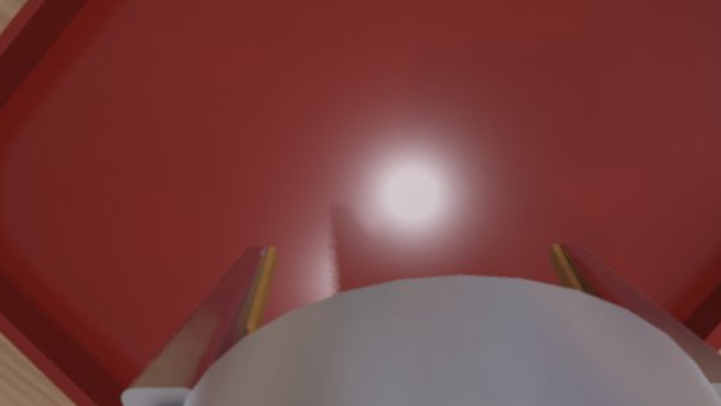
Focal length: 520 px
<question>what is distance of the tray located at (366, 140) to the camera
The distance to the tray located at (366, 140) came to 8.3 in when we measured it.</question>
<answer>8.3 in</answer>
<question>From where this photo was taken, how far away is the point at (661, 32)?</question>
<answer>7.8 in</answer>
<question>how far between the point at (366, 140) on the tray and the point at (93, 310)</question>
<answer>5.3 in</answer>
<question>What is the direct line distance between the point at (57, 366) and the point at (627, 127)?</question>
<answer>9.4 in</answer>
